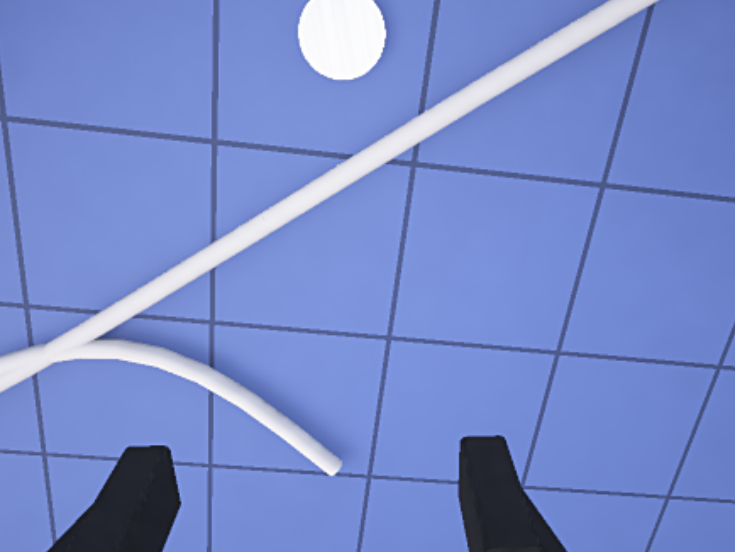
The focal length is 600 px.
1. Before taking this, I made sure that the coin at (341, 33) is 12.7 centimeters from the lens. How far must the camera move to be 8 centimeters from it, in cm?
4.7 centimeters
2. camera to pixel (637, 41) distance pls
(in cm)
around 13.1 centimeters
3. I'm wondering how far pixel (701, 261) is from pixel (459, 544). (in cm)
around 10.7 centimeters
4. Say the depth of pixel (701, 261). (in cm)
around 15 centimeters
